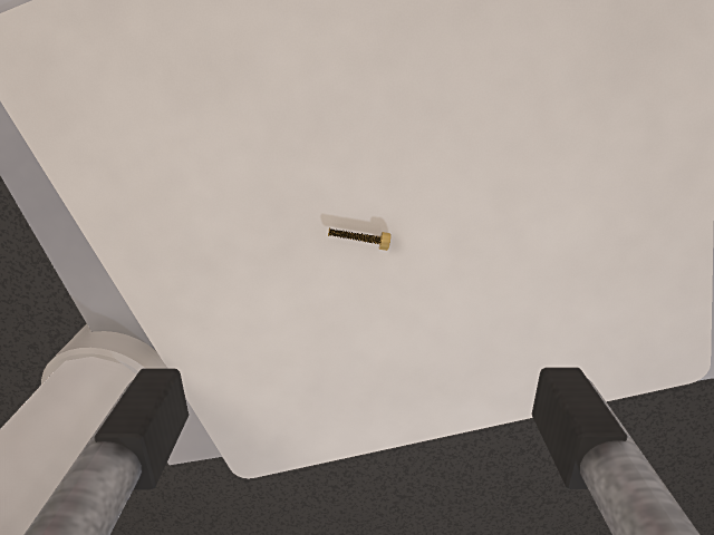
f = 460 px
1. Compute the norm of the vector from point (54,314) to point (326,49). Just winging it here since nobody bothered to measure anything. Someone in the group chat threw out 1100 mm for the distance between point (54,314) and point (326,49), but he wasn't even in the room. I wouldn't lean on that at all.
about 1078 mm
